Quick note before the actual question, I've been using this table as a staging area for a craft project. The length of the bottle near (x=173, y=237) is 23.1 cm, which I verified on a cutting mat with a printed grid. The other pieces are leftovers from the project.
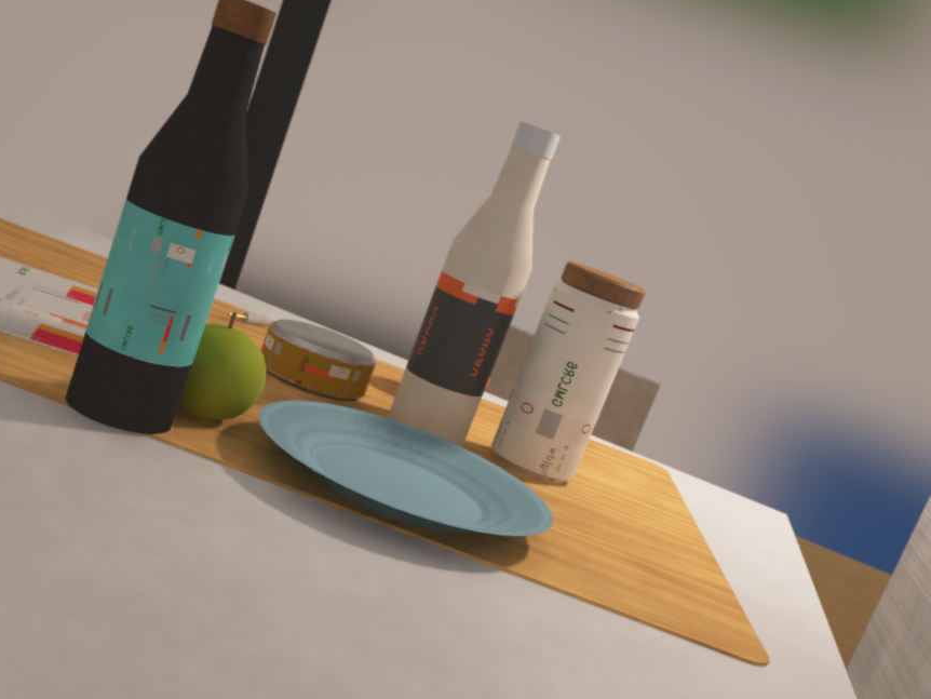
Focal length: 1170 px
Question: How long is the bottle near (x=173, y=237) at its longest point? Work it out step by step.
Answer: Real span = 23.1 cm, as given
So the length is 23.1 cm.
